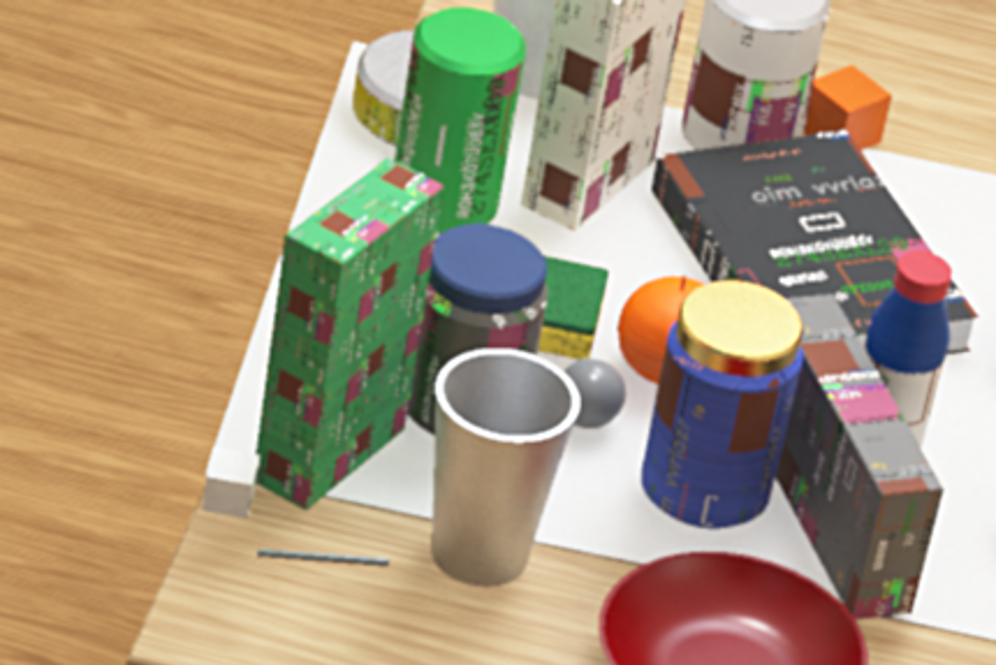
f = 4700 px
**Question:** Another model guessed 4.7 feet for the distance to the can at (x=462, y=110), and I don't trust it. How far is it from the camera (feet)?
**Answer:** 8.9 feet

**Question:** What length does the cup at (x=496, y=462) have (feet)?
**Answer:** 0.4 feet

